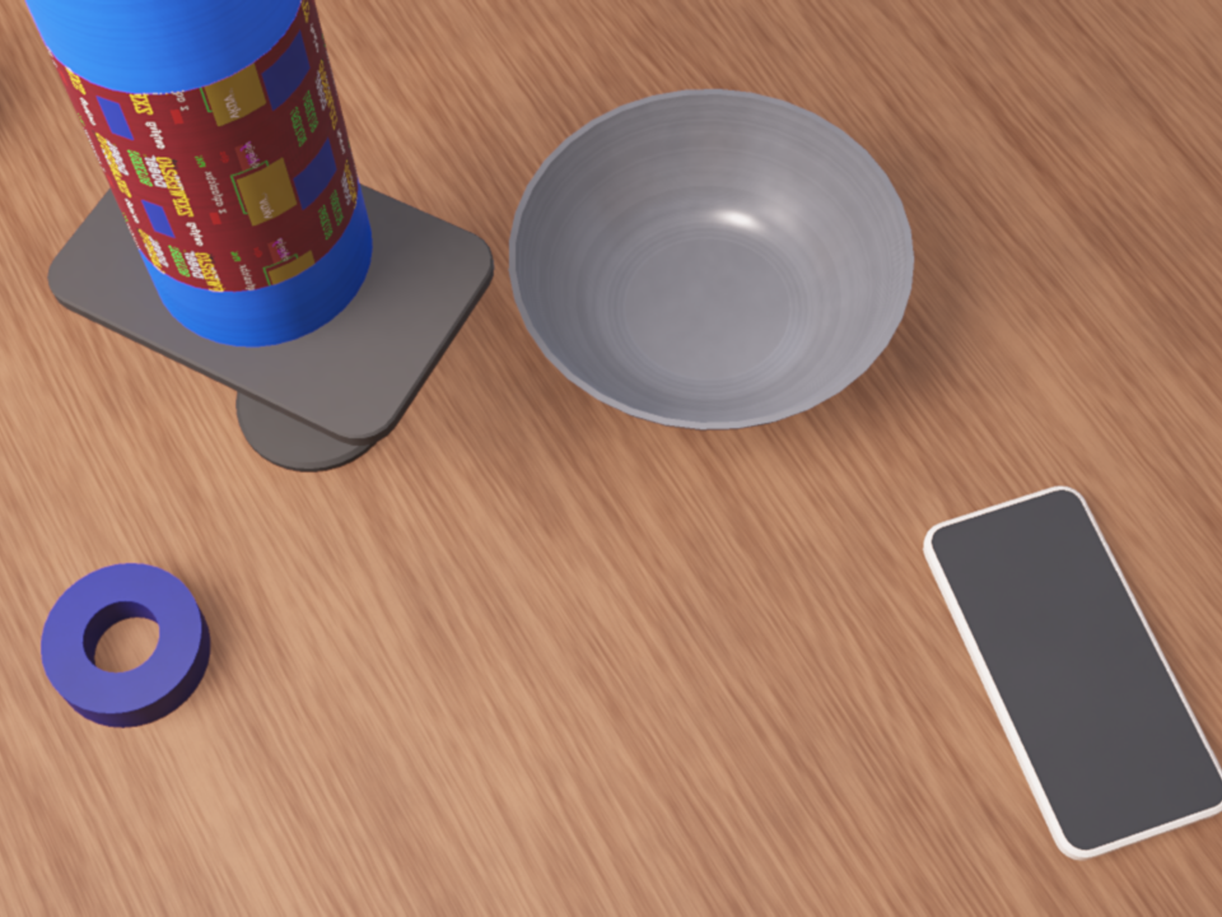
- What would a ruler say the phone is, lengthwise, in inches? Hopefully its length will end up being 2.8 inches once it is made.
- 6 inches
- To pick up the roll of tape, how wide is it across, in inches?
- 2.6 inches
